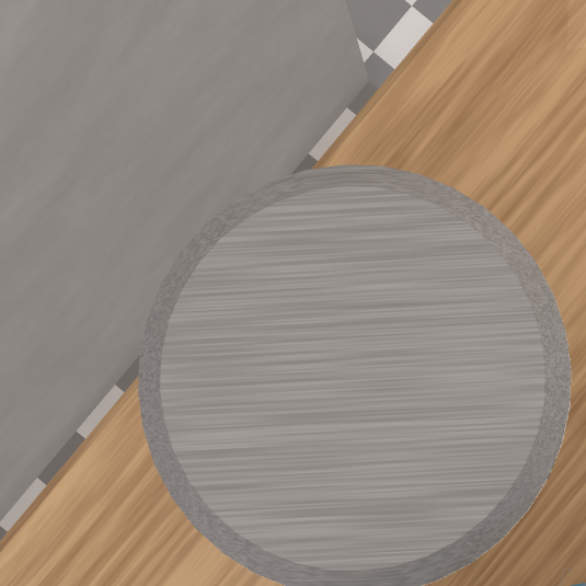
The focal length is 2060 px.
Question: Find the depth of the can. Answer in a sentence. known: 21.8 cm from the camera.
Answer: It's 21.8 cm away.

